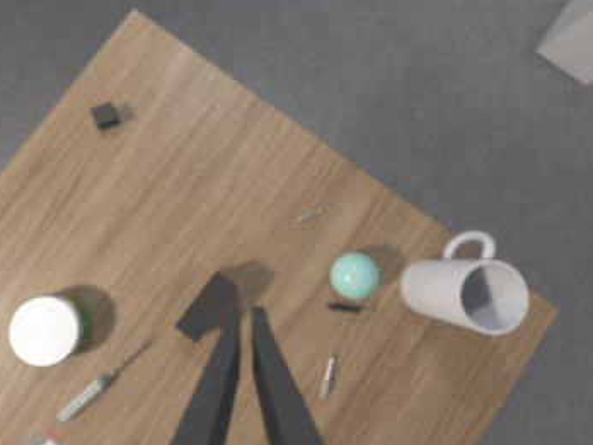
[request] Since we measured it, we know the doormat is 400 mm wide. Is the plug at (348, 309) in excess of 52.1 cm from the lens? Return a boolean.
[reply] False
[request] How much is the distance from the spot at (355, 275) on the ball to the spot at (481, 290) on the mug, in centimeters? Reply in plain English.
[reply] The vector from the spot at (355, 275) on the ball to the spot at (481, 290) on the mug has a length of 15.2 cm.
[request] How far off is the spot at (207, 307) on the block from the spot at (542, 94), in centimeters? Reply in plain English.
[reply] The vector from the spot at (207, 307) on the block to the spot at (542, 94) has a length of 184.4 cm.
